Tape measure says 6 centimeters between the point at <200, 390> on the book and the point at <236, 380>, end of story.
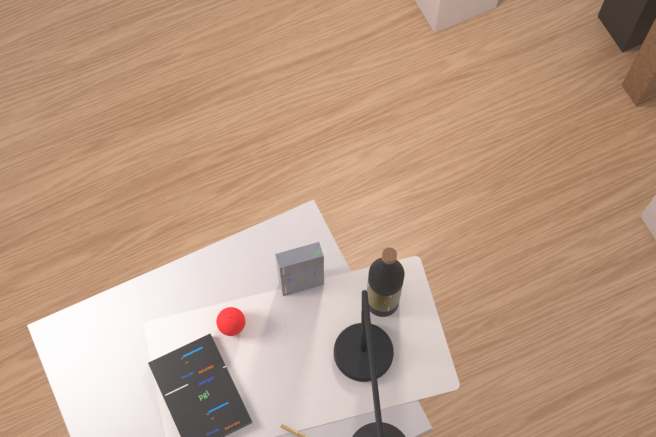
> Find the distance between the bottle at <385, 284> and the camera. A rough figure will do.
159 centimeters
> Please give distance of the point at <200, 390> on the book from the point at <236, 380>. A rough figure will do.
6 centimeters
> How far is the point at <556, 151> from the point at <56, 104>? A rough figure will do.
119 centimeters
